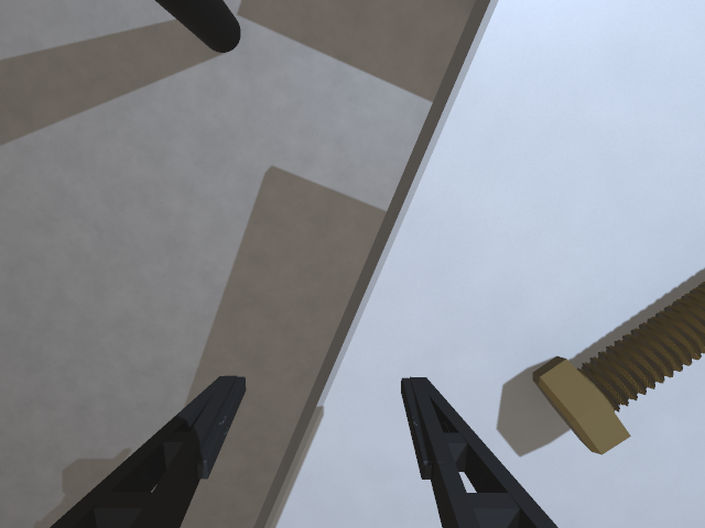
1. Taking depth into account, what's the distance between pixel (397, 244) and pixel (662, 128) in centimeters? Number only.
10.1
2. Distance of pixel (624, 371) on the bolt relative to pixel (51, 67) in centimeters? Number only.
123.8
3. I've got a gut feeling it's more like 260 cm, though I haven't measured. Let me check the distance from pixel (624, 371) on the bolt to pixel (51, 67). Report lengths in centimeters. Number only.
123.8
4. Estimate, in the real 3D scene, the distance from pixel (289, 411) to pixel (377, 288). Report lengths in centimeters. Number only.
116.9
